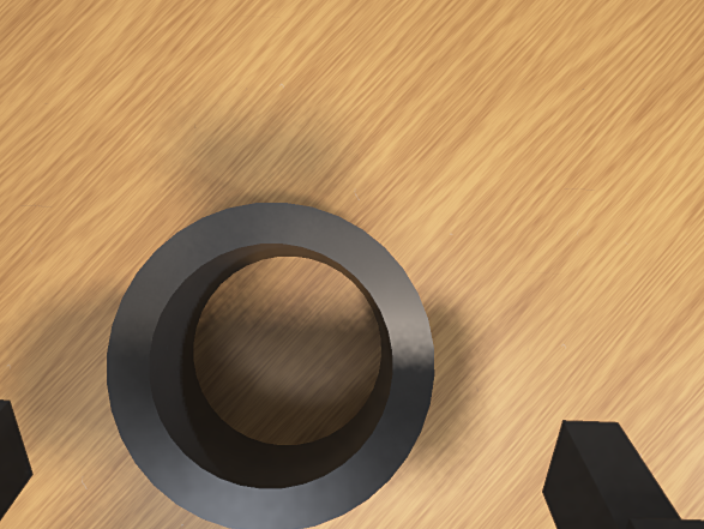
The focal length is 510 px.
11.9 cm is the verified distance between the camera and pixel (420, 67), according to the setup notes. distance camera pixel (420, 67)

11.9 cm

